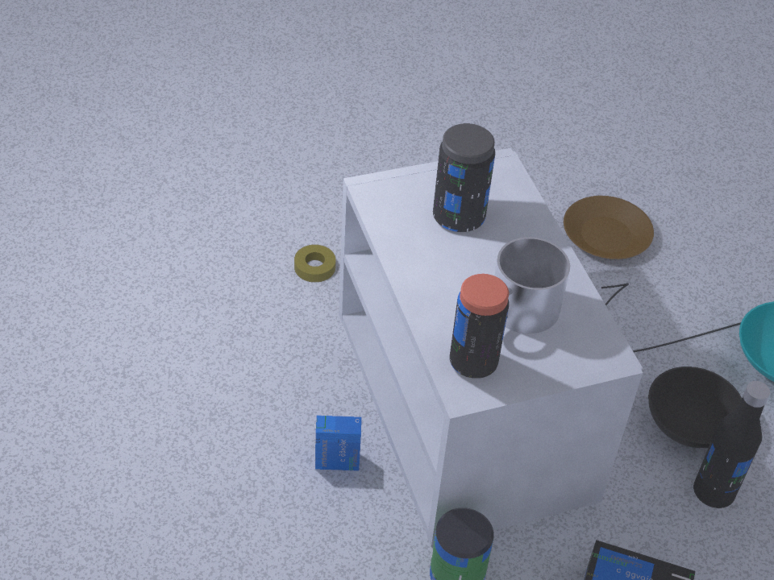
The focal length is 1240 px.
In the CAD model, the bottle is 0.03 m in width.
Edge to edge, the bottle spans 0.03 m.
